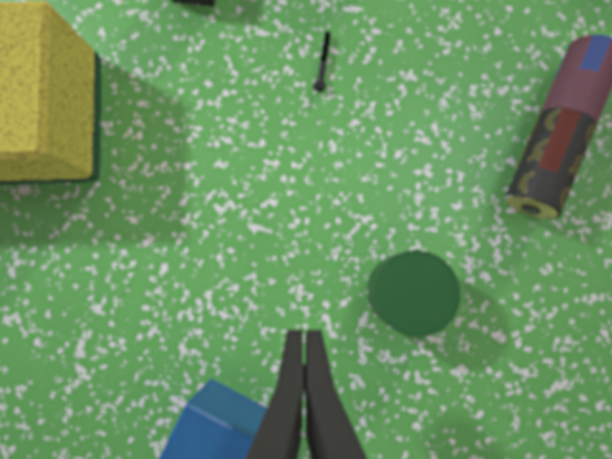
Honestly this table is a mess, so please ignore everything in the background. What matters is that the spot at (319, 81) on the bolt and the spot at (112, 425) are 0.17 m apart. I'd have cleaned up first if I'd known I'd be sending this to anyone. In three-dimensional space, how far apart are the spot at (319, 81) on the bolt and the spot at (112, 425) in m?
0.17 m
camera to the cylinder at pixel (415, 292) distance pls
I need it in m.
Approx. 0.165 m
